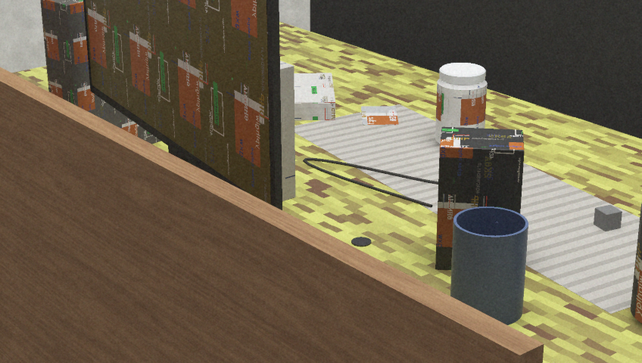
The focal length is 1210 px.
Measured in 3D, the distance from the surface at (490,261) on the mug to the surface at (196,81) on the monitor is 0.37 m.
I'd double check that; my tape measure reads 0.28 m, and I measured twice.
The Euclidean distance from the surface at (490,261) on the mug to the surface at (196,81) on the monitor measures 0.28 m.
